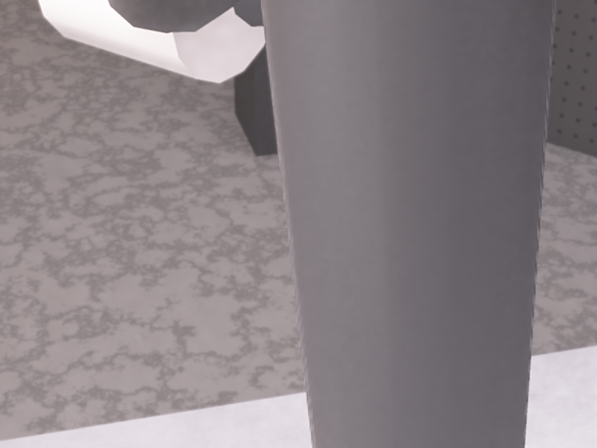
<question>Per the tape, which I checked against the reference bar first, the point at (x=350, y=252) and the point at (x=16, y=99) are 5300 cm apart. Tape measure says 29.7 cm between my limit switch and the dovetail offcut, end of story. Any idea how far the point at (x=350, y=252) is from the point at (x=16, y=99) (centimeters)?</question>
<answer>That 5300 cm doesn't fit this picture. I'd estimate 301.7 cm.</answer>
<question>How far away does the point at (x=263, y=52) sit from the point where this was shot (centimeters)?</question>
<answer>265.3 cm</answer>
